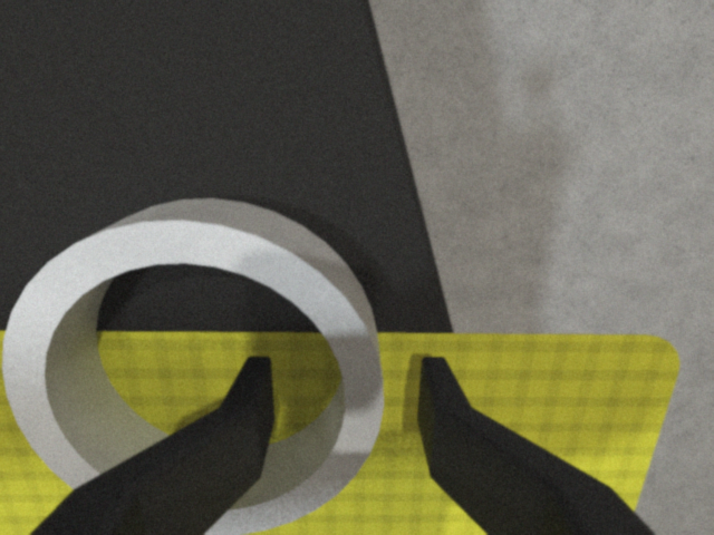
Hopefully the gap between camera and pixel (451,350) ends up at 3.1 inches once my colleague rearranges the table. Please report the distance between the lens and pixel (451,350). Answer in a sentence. The camera sees pixel (451,350) at a depth of 5.4 inches.
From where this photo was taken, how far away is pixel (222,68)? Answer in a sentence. Pixel (222,68) is at a depth of 4.3 inches.
